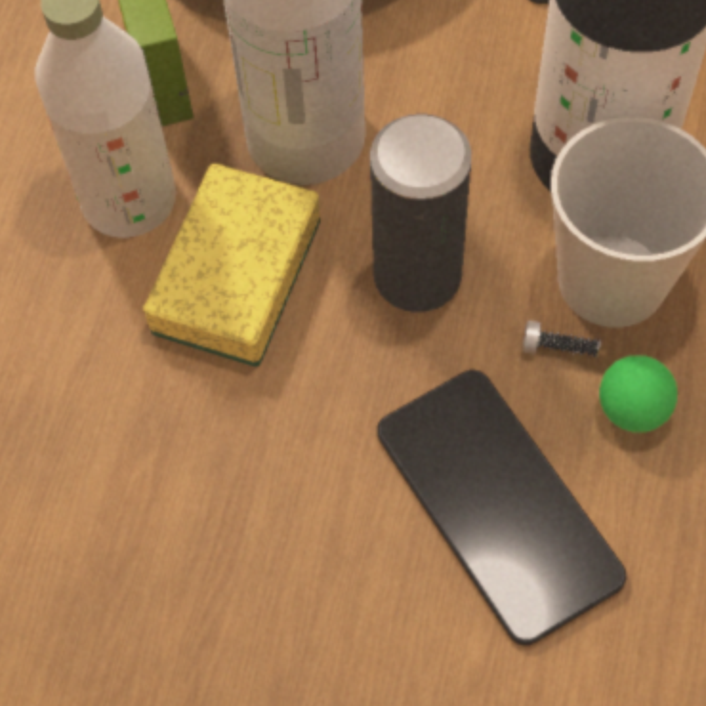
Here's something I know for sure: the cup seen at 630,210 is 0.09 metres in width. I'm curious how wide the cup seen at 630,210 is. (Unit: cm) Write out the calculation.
Real size ≈ 9.0 cm (your figure)
No estimate is needed, so the answer is 9.0 cm.
